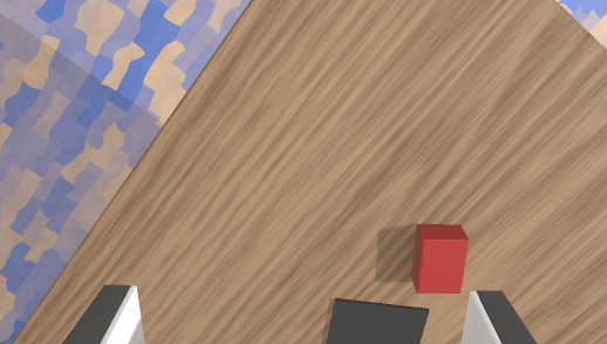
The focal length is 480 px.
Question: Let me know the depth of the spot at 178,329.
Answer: roughly 0.473m

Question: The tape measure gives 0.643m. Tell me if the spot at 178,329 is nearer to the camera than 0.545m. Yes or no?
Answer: no

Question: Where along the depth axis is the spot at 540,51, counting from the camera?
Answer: roughly 0.49m

